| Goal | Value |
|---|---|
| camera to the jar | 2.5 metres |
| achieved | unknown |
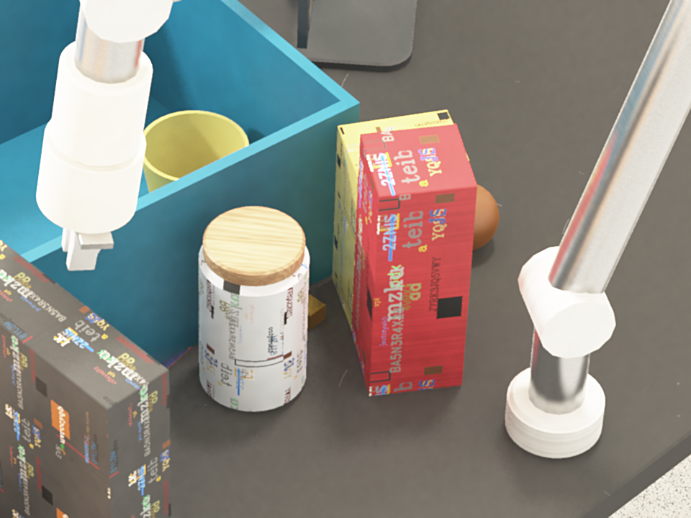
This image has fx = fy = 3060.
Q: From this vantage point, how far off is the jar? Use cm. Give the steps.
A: Real size: about 16.1 cm
Edges: (254, 206), (254, 411)
Apparent size = 411 - 206 = 205 px
Depth = focal length * real size / apparent size = 3060 * 16.1 / 205 = 240.3 cm
